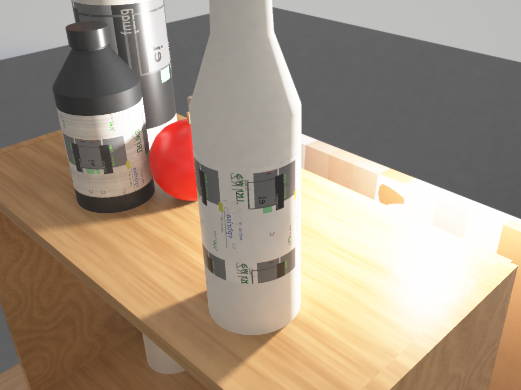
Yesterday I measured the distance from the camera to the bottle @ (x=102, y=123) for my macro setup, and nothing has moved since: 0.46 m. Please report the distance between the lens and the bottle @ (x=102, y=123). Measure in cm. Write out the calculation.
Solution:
Depth ≈ 46.0 cm (your figure)
There's nothing to calculate: the depth is 46.0 cm.
